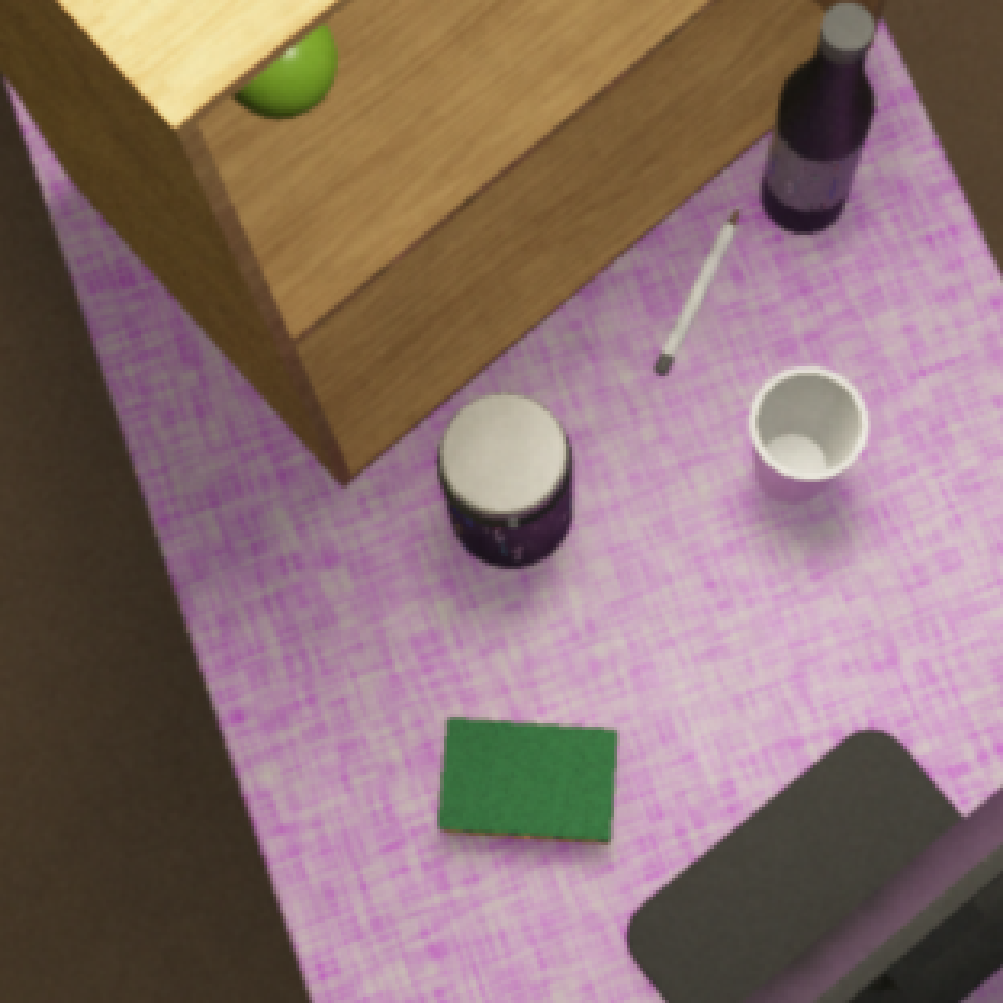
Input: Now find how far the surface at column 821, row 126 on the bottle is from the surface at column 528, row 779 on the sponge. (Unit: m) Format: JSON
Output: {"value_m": 0.441}
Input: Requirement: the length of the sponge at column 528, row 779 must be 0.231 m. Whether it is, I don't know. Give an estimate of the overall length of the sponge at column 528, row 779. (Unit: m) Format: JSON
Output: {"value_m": 0.109}
